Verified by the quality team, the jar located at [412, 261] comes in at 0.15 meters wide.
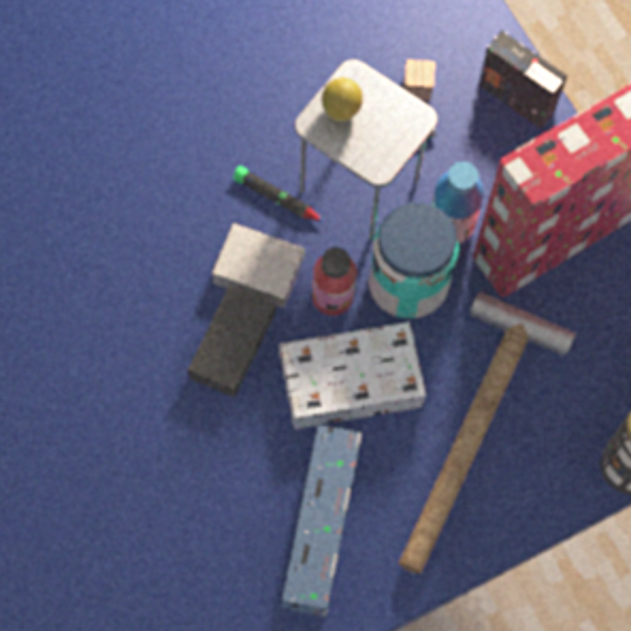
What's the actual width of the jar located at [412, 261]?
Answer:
0.15 meters.
